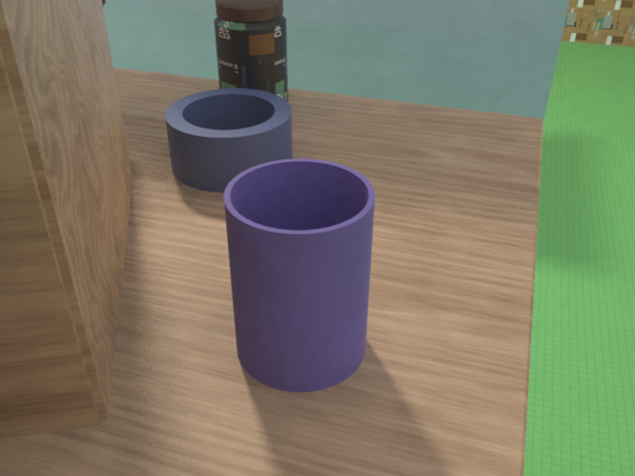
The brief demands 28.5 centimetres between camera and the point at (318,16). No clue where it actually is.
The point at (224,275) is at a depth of 42.8 centimetres.
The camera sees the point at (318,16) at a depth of 83.1 centimetres.
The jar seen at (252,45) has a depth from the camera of 59.6 centimetres.
